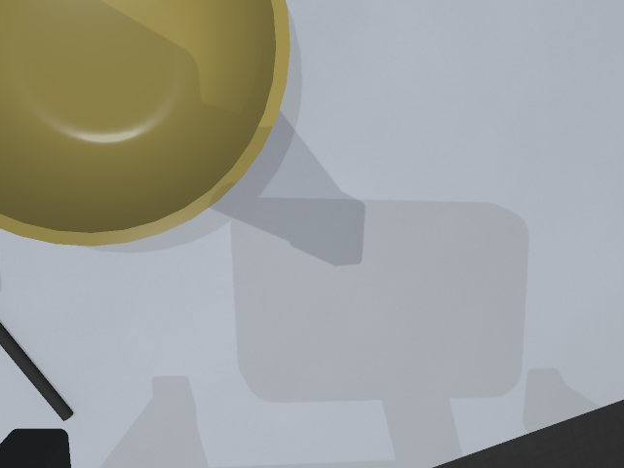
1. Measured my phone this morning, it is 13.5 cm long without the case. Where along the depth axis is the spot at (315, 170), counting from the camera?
Estimated at 15.3 cm.
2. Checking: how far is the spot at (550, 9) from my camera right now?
15.3 cm from the camera.
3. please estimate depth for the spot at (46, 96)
It's about 13.3 cm away.
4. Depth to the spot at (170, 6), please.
Roughly 13.3 cm from the viewpoint.
